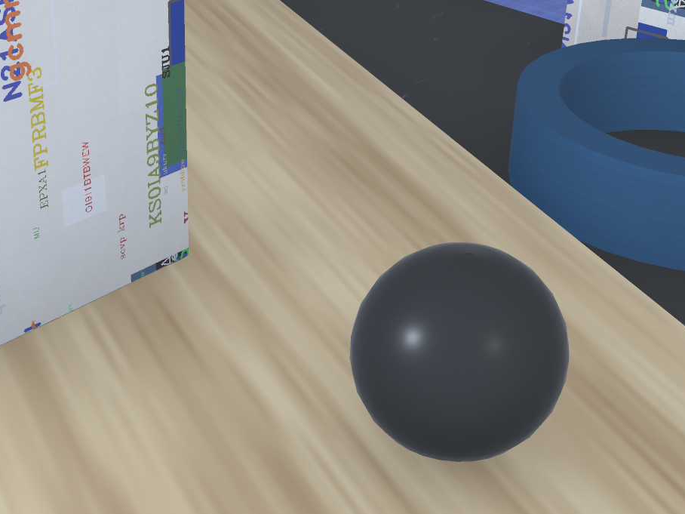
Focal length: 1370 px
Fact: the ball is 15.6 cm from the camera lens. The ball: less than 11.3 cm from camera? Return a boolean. false
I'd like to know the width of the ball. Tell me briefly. 2.6 cm
